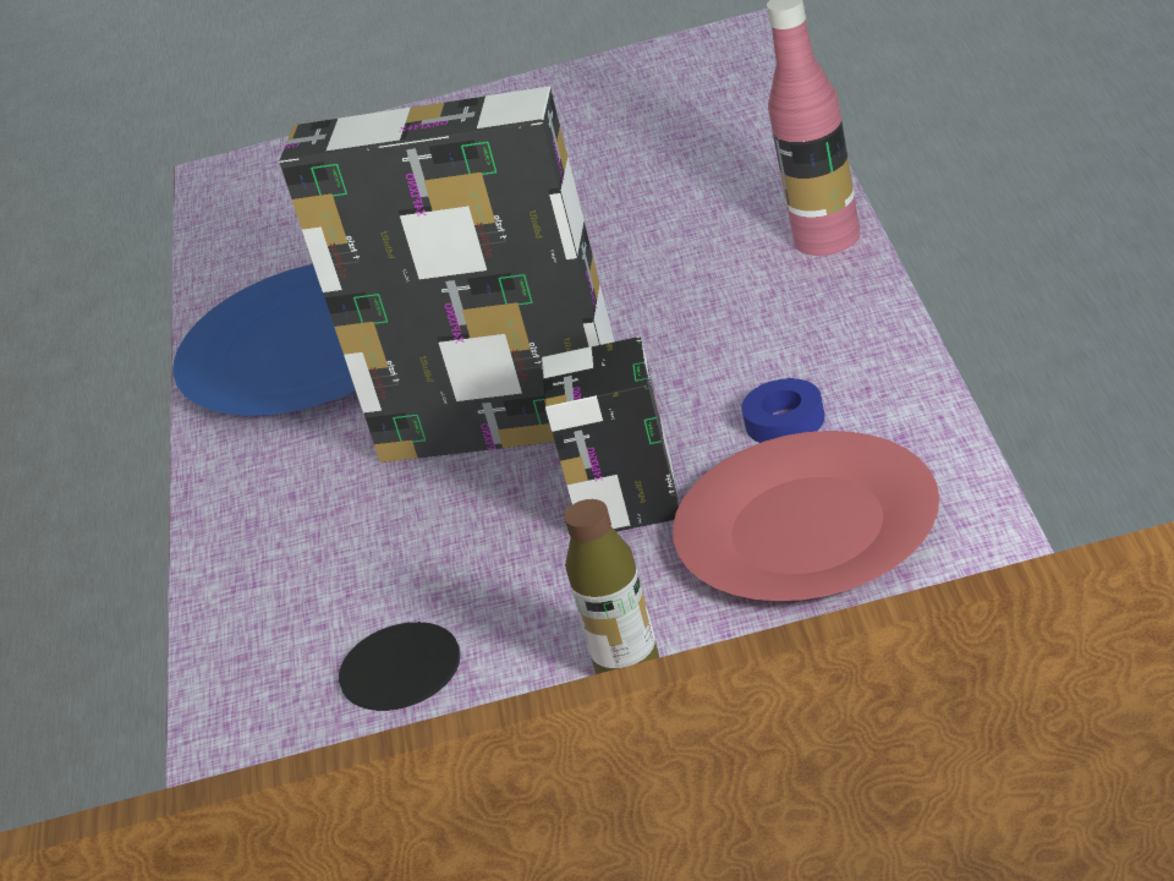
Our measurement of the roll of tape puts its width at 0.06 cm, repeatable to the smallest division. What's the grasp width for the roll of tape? 0.06 cm can't be right. It looks like about 0.06 meters.
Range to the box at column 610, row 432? Maybe 1.68 meters.
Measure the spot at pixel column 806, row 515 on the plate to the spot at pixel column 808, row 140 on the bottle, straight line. Roughly 0.39 meters in a straight line.
